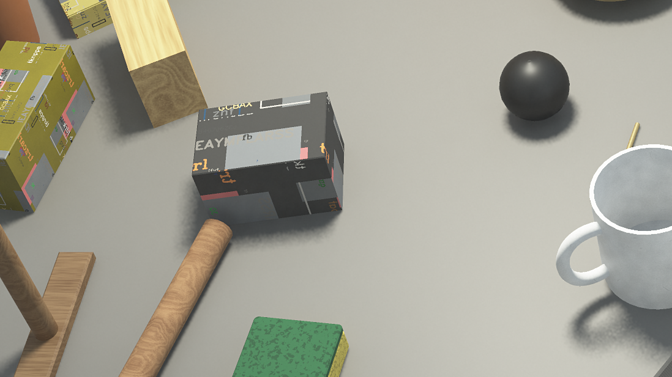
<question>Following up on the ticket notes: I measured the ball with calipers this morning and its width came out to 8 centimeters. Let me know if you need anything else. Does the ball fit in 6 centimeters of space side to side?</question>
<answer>no</answer>
